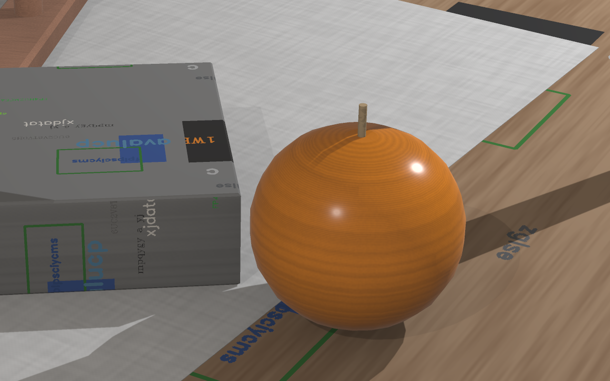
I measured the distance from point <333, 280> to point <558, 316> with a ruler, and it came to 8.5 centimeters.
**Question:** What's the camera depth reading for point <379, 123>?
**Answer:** Approximately 63.4 centimeters.

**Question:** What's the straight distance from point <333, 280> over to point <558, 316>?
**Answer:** 8.5 centimeters.

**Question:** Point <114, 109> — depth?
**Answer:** Approximately 55.7 centimeters.

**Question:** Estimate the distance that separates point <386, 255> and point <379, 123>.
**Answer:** Approximately 17.9 centimeters.

